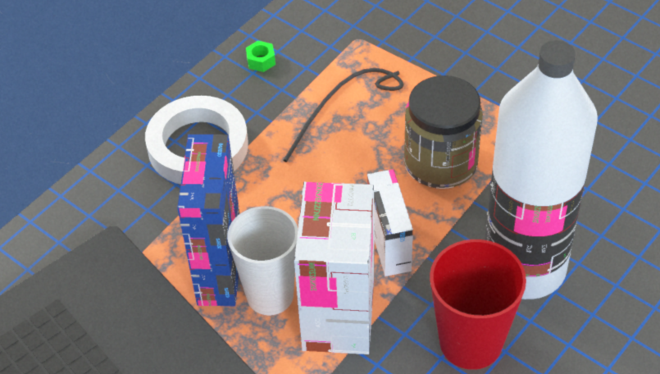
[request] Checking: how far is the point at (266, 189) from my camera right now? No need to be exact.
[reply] Around 1.39 m.
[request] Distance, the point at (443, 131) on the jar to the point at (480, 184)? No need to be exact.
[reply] Around 0.11 m.
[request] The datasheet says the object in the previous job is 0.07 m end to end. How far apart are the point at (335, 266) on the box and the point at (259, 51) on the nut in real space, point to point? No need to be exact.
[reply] Around 0.45 m.
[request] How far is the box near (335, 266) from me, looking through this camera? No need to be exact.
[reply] Around 1.14 m.
